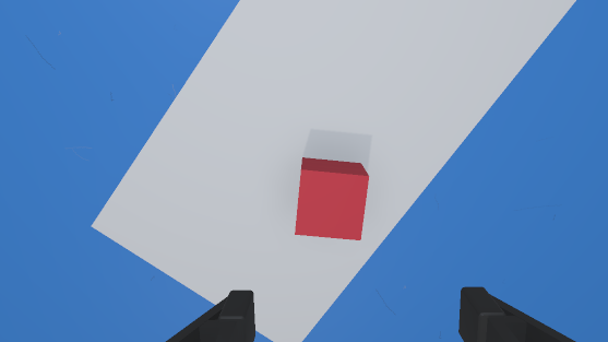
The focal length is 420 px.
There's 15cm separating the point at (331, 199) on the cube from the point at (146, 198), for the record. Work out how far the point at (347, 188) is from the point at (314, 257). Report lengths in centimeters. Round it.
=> 9
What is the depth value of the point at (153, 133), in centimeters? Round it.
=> 33
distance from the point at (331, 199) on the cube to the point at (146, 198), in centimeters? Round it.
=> 15
